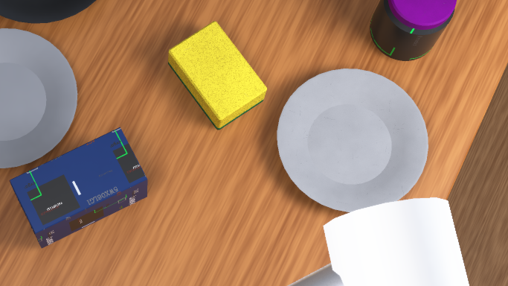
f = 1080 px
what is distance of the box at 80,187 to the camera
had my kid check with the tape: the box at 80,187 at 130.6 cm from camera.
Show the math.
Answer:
Distance from the camera: about 130.6 cm (given)
No estimate is needed, so the answer is 130.6 cm.
